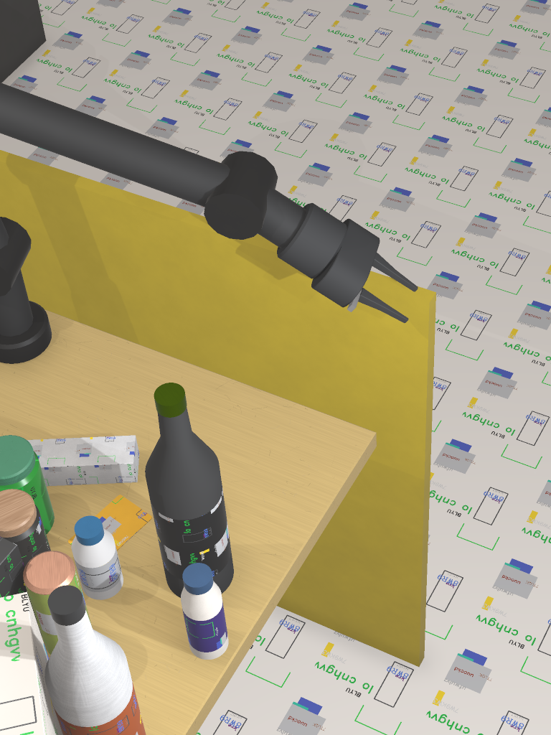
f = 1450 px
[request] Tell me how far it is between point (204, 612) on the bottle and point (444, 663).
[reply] approx. 1 metre
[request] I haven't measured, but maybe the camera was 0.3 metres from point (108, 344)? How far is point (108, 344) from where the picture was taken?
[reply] approx. 1.9 metres
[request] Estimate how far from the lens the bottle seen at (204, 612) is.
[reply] approx. 1.5 metres
